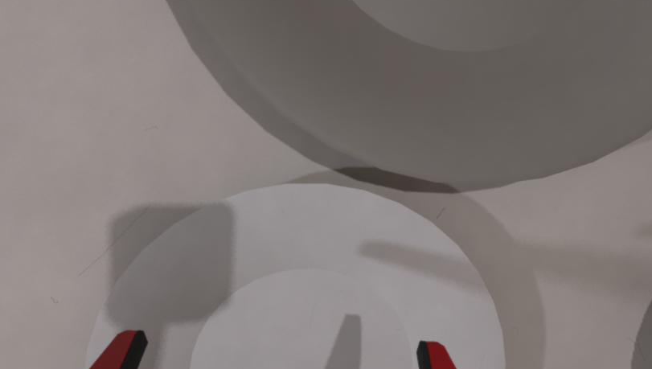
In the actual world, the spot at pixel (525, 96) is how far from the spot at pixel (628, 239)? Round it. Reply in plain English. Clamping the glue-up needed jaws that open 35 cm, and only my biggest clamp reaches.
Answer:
It's about 8 cm.
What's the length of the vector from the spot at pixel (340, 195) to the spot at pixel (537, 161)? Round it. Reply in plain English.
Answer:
Estimated: 7 cm.
